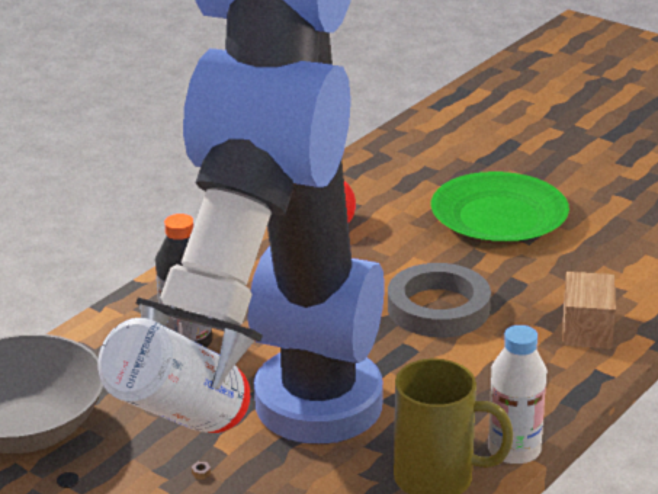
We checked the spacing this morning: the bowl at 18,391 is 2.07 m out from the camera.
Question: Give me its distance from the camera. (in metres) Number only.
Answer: 2.07

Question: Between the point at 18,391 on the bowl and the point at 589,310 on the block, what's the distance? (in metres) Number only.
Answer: 0.76

